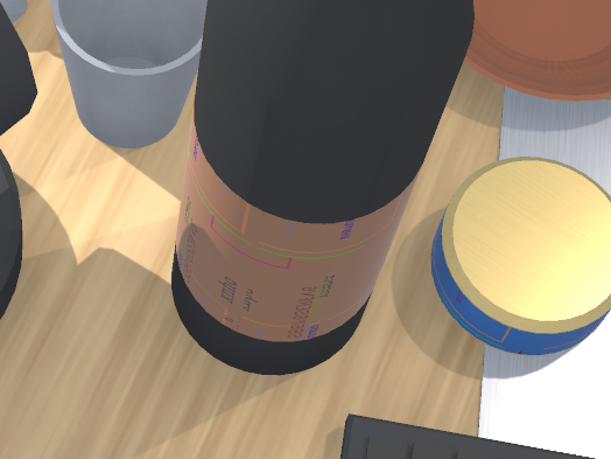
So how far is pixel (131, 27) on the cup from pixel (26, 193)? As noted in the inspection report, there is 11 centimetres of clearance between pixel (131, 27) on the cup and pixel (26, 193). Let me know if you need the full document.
11 centimetres
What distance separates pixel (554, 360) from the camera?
96.7 centimetres
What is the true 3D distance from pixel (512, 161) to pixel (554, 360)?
11 centimetres
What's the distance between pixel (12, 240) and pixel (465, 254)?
23.8 centimetres
